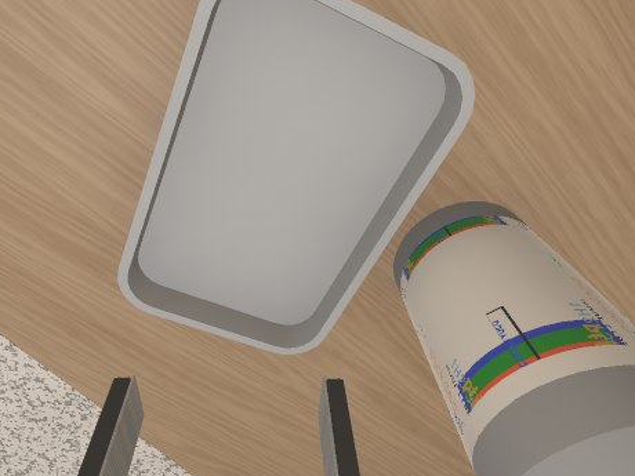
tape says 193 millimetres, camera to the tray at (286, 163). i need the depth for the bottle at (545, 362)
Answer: 132 millimetres
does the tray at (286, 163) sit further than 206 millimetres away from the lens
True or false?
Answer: False
